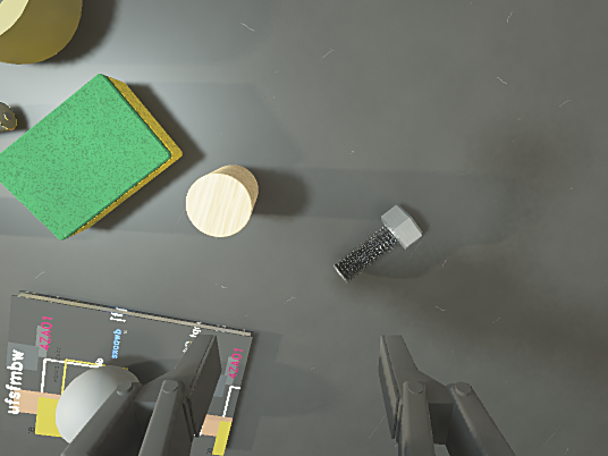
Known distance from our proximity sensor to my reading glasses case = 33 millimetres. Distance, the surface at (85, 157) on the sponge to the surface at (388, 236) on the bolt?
218 millimetres
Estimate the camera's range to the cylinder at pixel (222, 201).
206 millimetres
